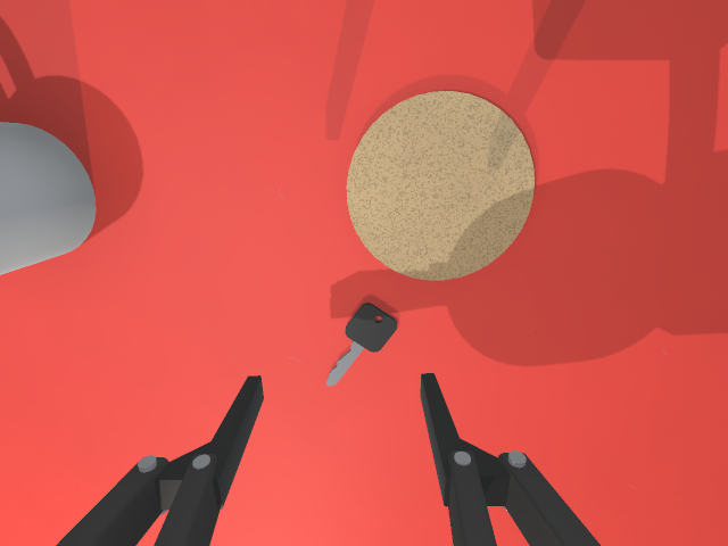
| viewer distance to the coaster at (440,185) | 17.8 cm |
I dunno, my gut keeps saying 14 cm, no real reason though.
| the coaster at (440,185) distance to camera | 17.8 cm |
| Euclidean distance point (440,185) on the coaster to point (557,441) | 16.3 cm |
